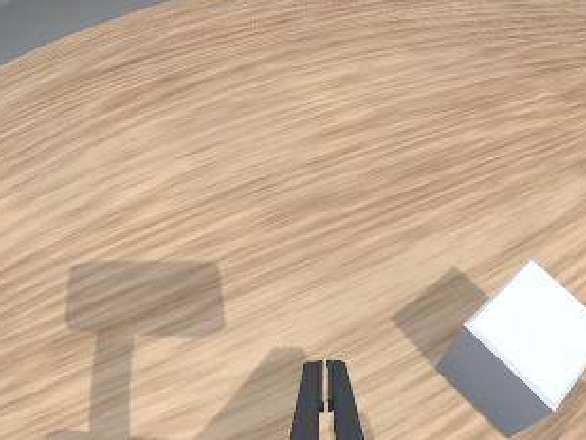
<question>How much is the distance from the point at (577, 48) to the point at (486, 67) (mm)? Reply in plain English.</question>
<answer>The distance is about 131 millimetres.</answer>
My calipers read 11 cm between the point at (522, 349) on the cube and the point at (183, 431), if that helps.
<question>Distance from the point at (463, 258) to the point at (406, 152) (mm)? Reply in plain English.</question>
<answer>Straight line: 67 millimetres.</answer>
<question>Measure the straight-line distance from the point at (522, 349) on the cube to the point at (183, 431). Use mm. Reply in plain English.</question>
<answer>It's 110 millimetres.</answer>
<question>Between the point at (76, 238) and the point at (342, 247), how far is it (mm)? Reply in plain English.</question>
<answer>Straight line: 122 millimetres.</answer>
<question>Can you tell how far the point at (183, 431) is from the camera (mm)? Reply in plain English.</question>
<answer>129 millimetres.</answer>
